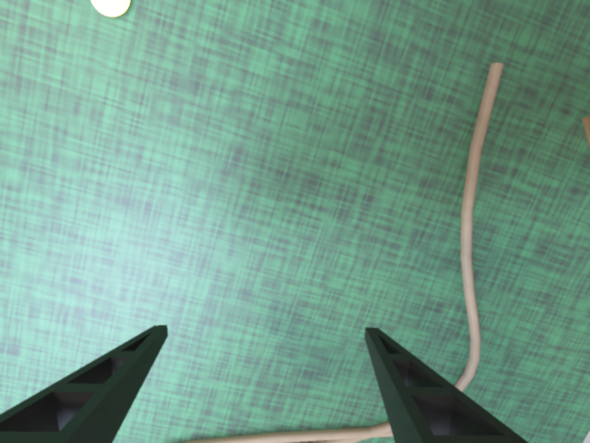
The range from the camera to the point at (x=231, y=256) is 194 millimeters.
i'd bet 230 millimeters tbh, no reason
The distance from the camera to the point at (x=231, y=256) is 194 millimeters.
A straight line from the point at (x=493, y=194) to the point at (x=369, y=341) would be 131 millimeters long.
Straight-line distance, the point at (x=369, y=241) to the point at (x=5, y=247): 197 millimeters.
